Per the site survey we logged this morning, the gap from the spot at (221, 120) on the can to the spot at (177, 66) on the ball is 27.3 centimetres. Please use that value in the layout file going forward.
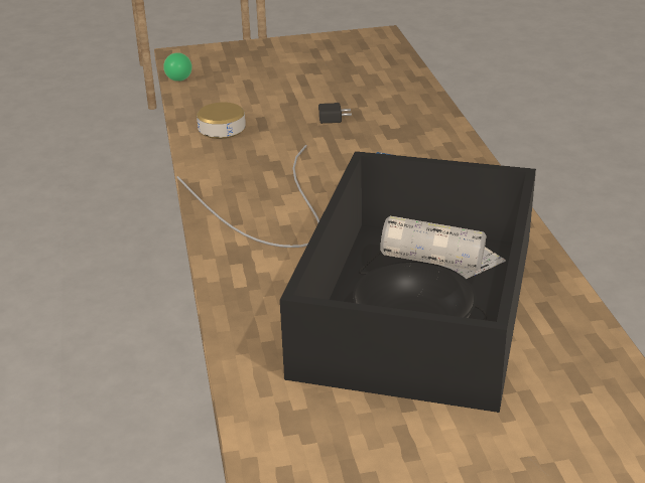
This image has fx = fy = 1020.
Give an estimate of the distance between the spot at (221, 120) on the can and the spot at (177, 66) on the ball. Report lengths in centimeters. 27.3 centimetres
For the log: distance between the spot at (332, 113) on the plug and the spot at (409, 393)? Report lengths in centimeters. 79.6 centimetres
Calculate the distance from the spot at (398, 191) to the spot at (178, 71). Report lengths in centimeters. 72.1 centimetres
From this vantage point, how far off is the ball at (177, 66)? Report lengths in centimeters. 209.9 centimetres
